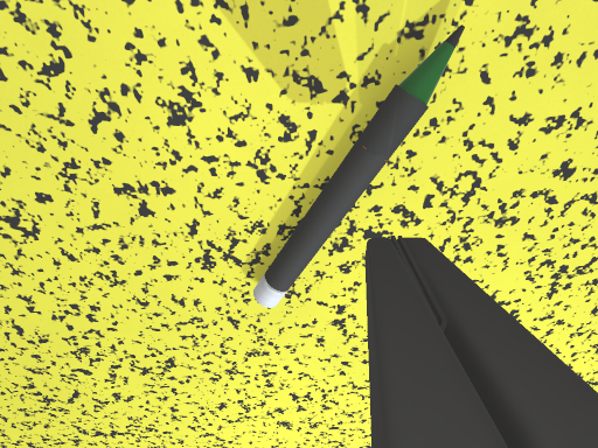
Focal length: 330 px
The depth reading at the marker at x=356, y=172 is 10.6 cm.
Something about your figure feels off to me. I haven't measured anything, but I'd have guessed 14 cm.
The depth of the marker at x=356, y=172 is 10.6 cm.
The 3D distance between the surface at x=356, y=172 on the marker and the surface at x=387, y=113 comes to 1.9 cm.
